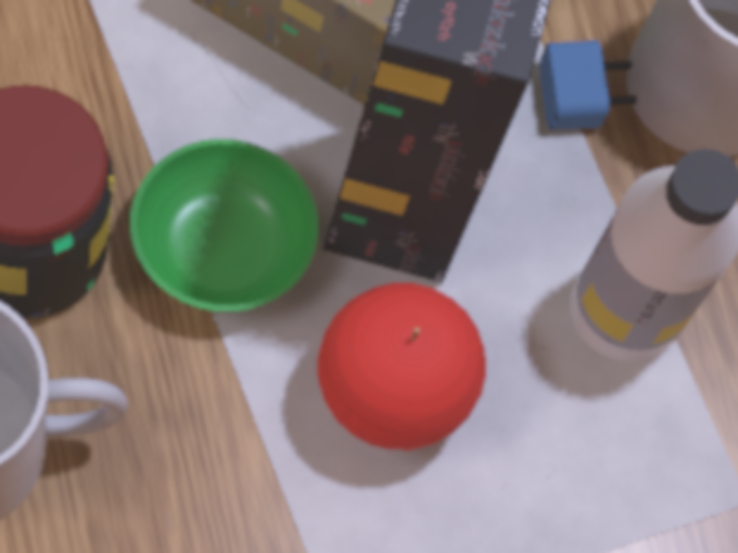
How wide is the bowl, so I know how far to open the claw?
0.087 m

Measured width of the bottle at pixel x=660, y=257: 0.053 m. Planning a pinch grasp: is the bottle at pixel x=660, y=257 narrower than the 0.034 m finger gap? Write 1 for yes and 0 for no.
0

